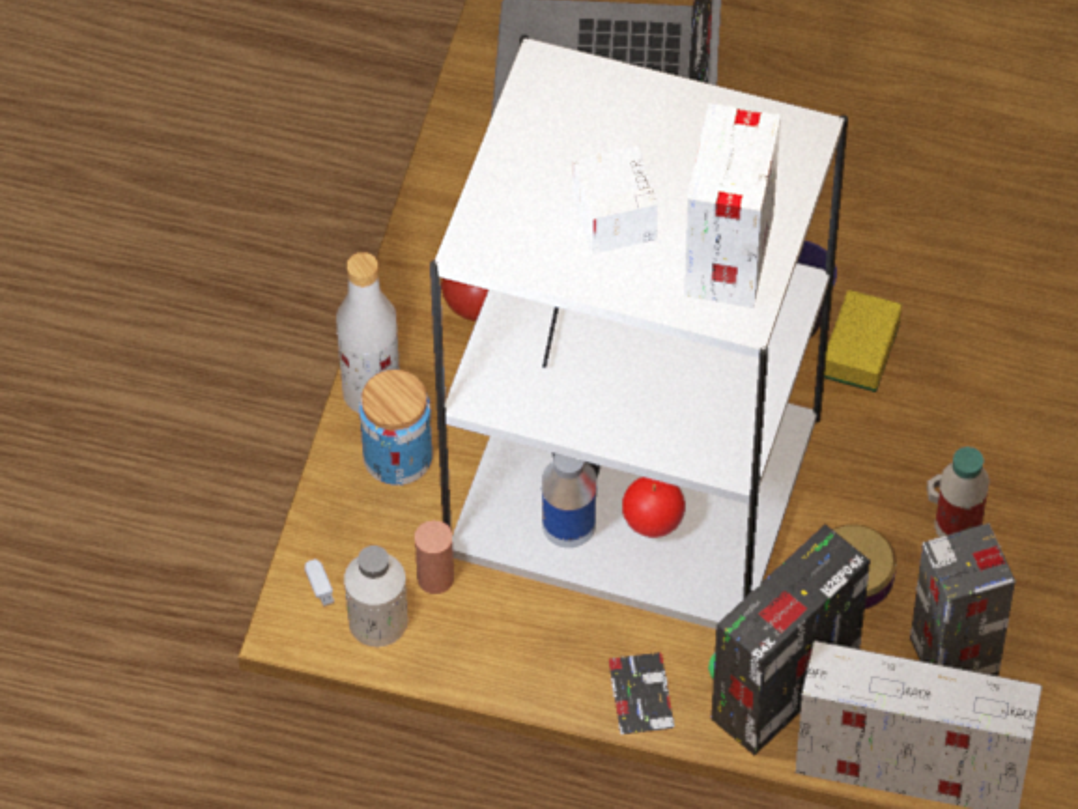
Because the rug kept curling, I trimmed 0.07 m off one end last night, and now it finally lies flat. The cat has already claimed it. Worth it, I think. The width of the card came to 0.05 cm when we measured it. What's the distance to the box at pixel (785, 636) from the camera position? About 4.06 m.
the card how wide I think there's been a mix-up: it looks like 0.05 m, not 0.05 cm.
